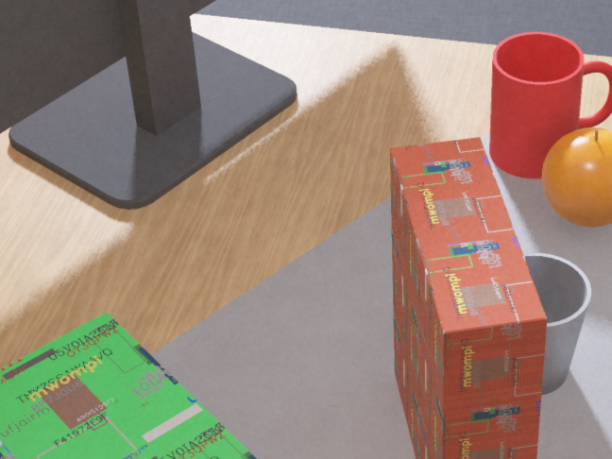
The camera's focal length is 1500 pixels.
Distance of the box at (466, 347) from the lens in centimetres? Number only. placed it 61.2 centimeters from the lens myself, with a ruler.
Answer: 61.2
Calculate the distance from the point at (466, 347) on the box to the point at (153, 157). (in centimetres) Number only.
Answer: 37.5
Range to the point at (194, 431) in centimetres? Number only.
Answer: 76.5
